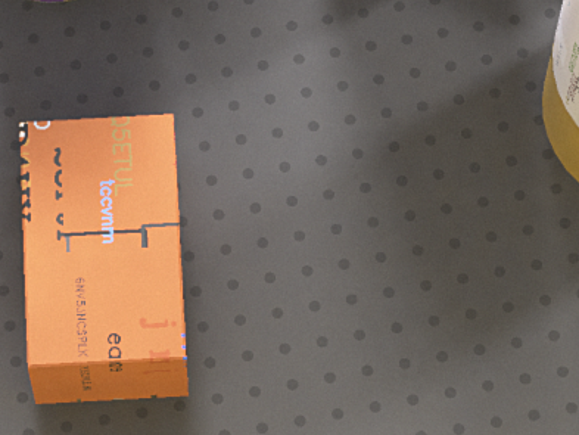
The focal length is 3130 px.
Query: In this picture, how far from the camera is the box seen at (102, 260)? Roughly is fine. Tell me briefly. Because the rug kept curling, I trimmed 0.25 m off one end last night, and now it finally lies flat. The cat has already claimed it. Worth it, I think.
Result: It's roughly 0.99 m from the lens.
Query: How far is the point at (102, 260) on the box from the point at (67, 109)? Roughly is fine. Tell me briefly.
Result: About 0.08 m.
